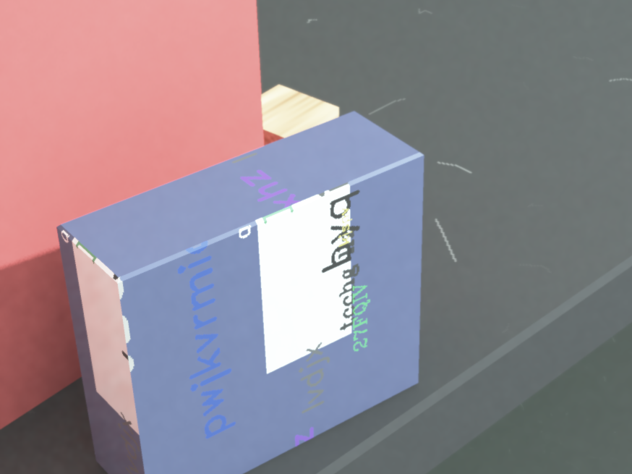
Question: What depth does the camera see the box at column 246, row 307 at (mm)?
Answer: 342

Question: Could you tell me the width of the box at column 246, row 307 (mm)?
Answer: 96

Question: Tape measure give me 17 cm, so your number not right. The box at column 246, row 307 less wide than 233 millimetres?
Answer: yes

